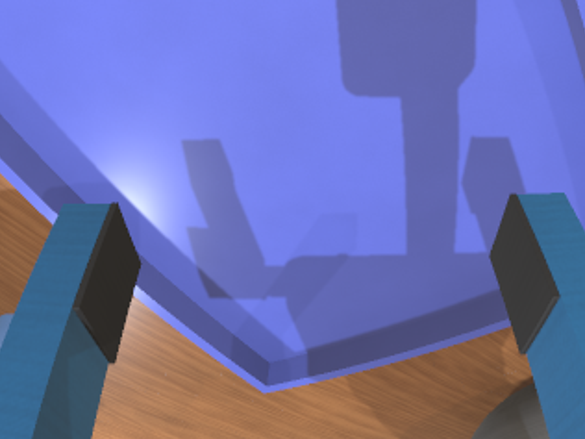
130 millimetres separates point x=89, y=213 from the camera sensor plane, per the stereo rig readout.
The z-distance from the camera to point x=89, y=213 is 130 millimetres.
